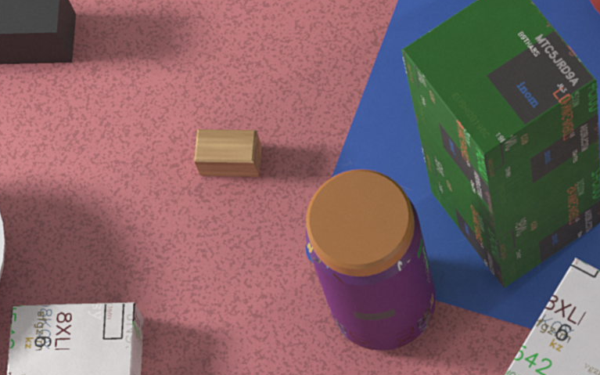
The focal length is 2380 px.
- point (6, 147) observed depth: 1.5 metres
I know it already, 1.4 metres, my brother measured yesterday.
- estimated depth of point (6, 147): 1.4 metres
